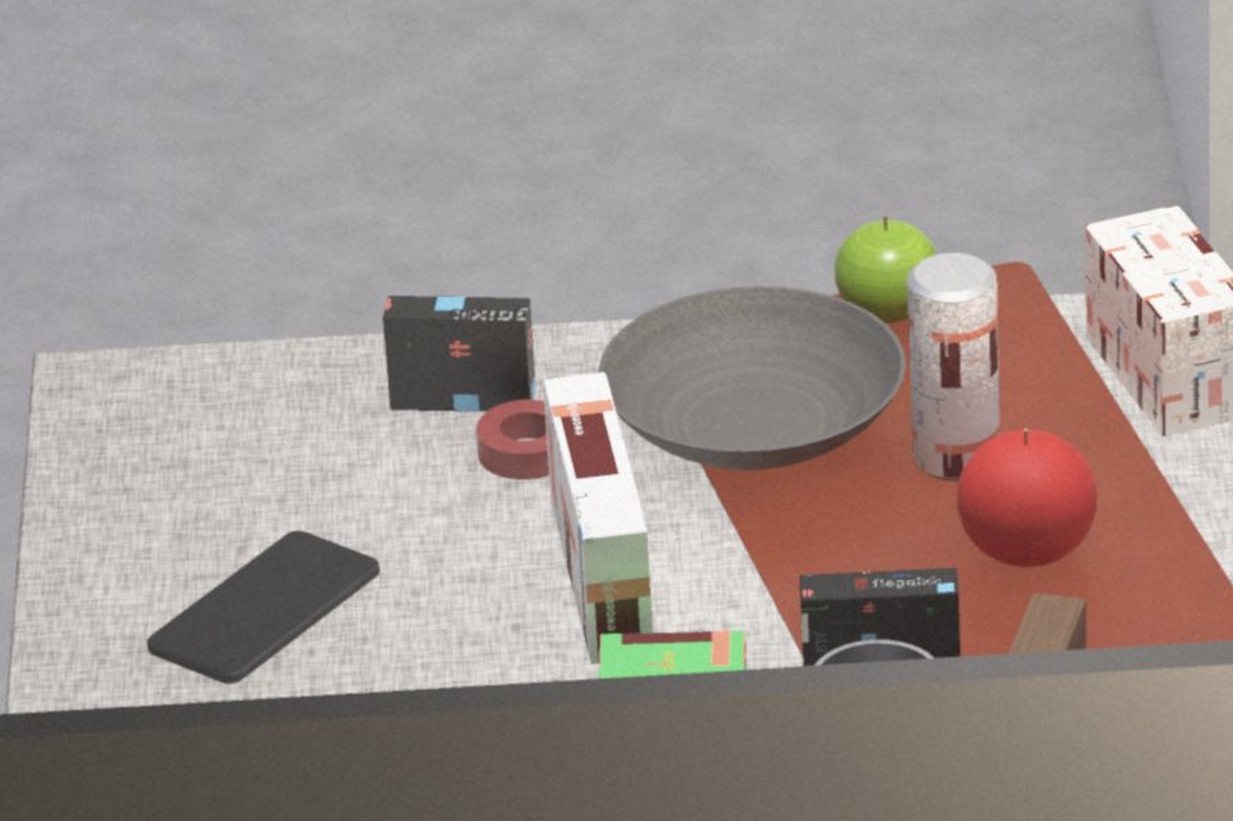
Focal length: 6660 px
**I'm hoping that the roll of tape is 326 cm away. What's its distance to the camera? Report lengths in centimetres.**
The roll of tape sits about 404 cm away.

